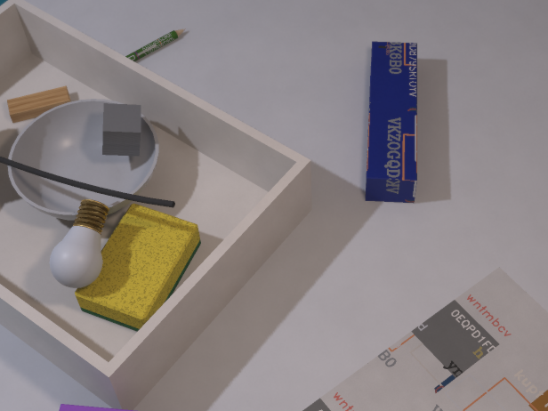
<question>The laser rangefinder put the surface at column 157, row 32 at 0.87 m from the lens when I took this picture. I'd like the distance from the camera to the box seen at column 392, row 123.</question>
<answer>It's 0.752 m away.</answer>
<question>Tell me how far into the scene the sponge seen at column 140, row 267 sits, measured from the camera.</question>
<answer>Depth: 0.685 m.</answer>
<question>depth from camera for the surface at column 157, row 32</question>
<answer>The camera is 0.87 m from the surface at column 157, row 32.</answer>
